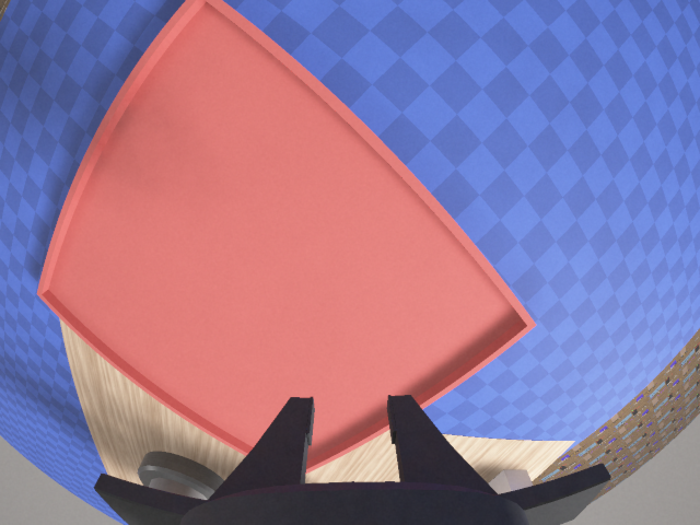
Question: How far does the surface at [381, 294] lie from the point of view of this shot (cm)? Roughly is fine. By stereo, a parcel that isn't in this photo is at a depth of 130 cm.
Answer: roughly 16 cm

